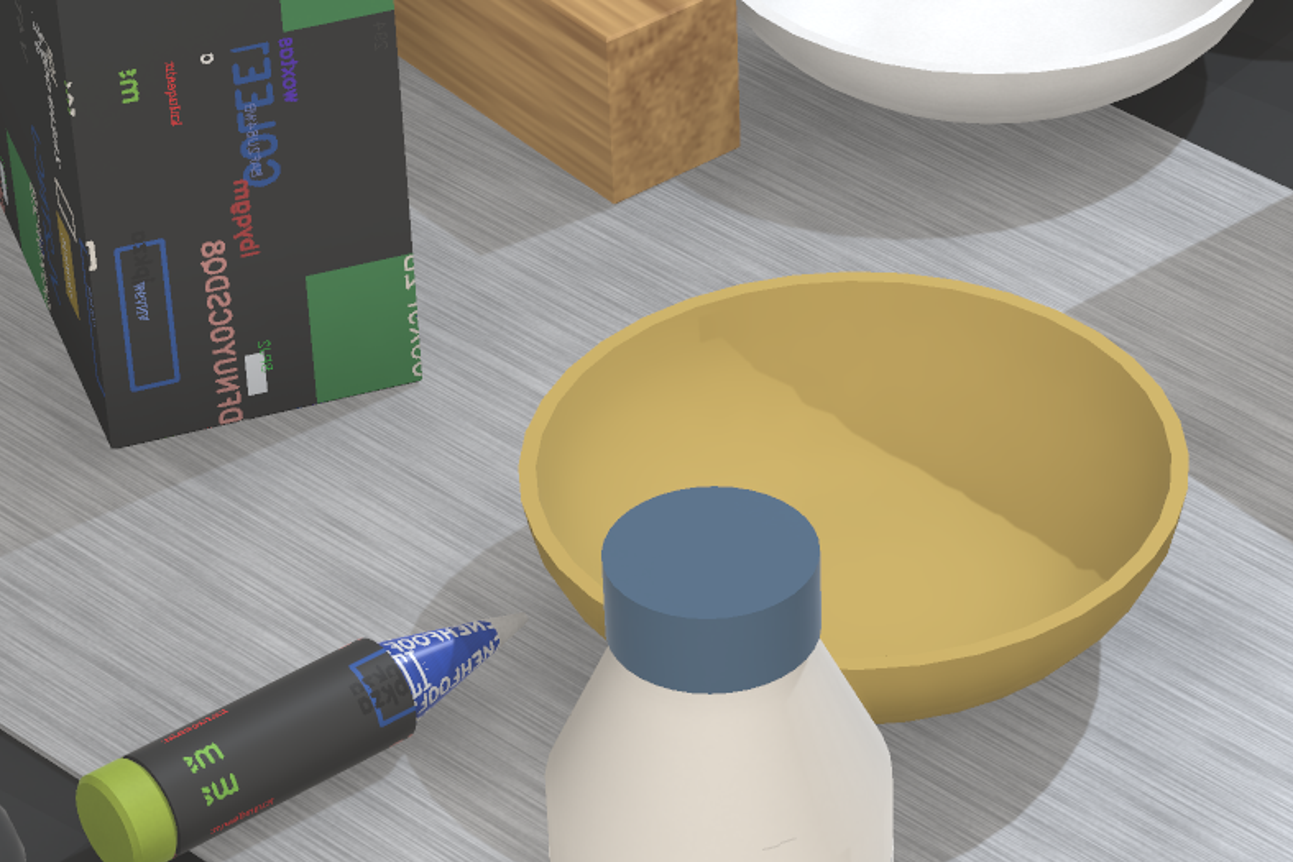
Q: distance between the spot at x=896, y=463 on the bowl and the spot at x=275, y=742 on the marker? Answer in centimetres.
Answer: 13.6
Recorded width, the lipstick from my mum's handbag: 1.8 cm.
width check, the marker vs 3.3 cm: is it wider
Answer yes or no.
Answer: No.
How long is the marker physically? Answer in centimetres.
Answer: 8.7
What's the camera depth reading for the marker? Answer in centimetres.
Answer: 86.8
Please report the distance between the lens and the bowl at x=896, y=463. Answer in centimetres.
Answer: 94.3
